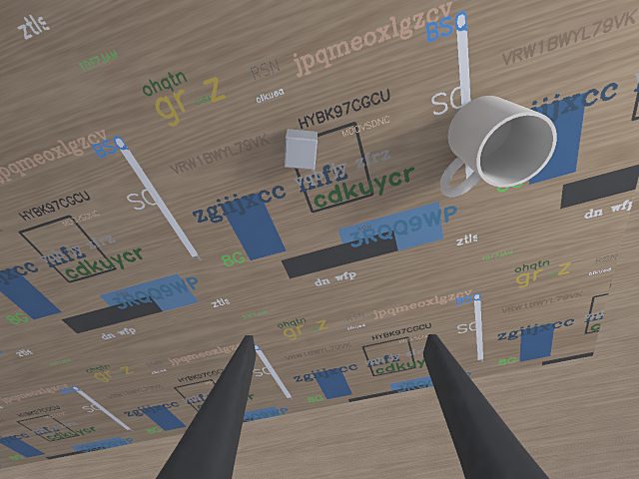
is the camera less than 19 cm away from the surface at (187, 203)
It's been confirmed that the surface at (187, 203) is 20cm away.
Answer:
No.
